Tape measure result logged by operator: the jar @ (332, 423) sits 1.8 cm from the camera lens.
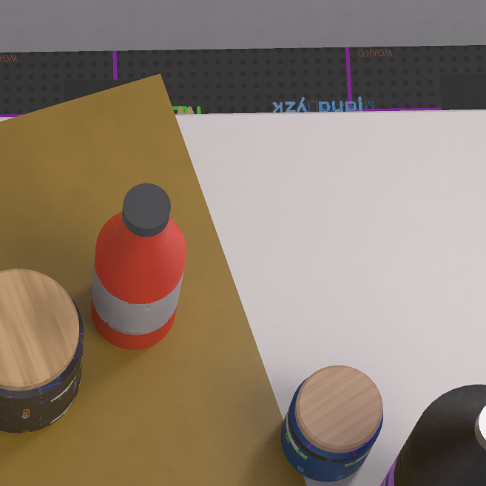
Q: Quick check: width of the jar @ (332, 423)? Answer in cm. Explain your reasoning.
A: 1.8 cm can't be right, so I'll go by the picture.
Depth ≈ 179.1 cm
Edges: (290, 402), (373, 444)
Apparent size = √((373 − 290)² + (444 − 402)²) = 93 px
Focal length ≈ 2690 px
Actual size = depth × apparent size / focal length = 179.1 × 93 / 2690 = 6.2 cm
